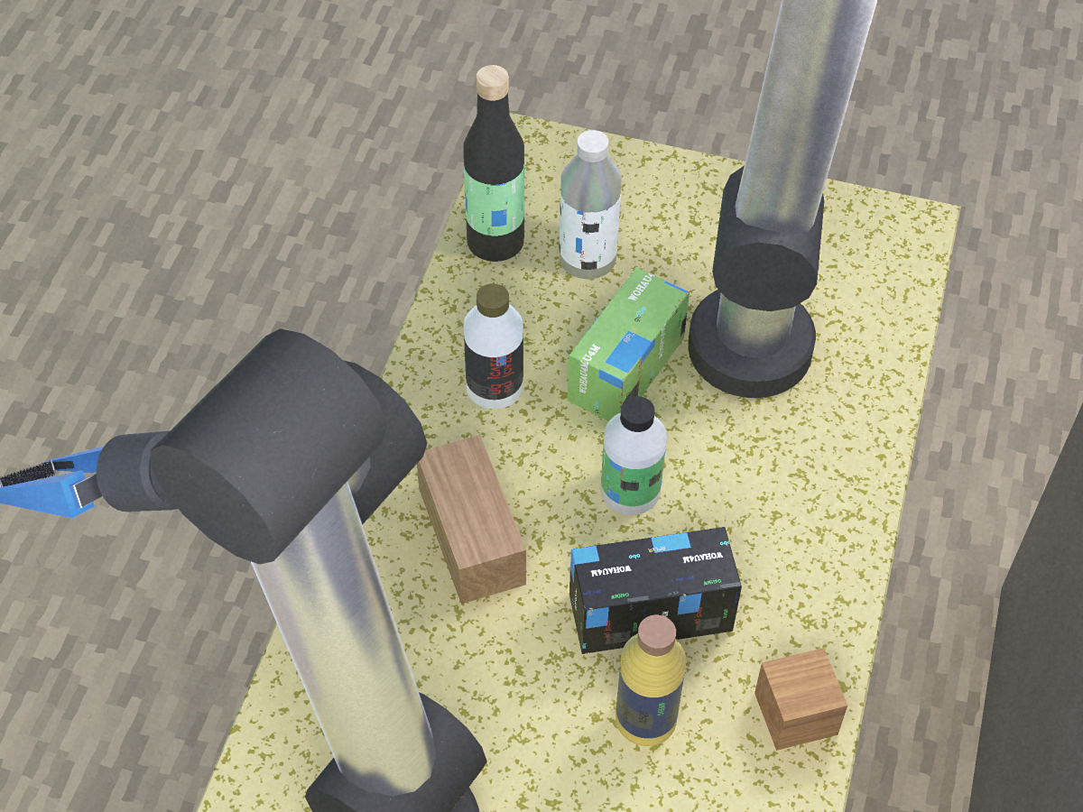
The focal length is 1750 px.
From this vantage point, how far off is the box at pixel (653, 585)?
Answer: Estimated at 4.9ft.
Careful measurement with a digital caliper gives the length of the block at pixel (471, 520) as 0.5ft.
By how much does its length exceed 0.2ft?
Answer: Going by the figure you gave, it's 0.3ft.
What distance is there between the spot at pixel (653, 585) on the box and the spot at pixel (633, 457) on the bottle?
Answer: 0.4ft
